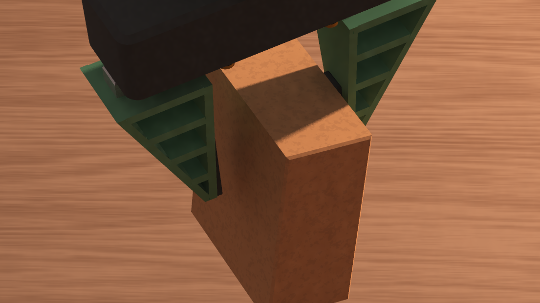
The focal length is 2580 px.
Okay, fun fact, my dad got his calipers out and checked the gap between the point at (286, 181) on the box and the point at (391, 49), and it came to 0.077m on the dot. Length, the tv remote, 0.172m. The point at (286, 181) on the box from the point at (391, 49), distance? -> The vector from the point at (286, 181) on the box to the point at (391, 49) has a length of 0.077m.
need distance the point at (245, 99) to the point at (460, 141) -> Straight-line distance, the point at (245, 99) to the point at (460, 141): 0.357m.
